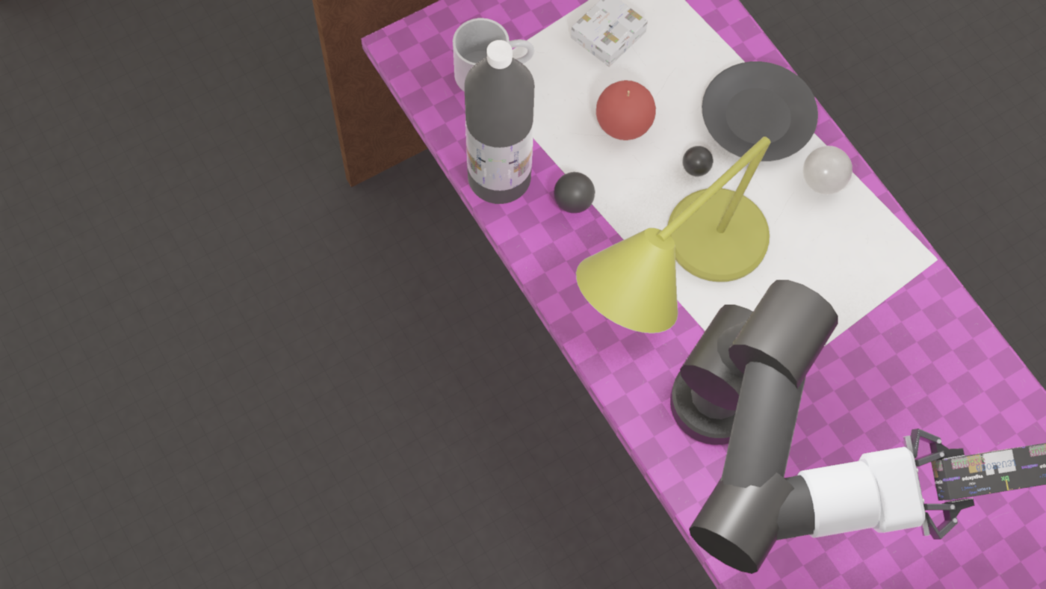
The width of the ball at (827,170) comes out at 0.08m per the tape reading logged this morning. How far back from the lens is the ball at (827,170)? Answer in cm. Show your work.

True span ≈ 8.0 cm (from the question)
Edges: (810, 153), (844, 187)
Apparent span = √((844 − 810)² + (187 − 153)²) = 48 px
Focal length ≈ 1520 px
Depth = focal length × true span / apparent span = 1520 × 8.0 / 48 = 253.3 cm
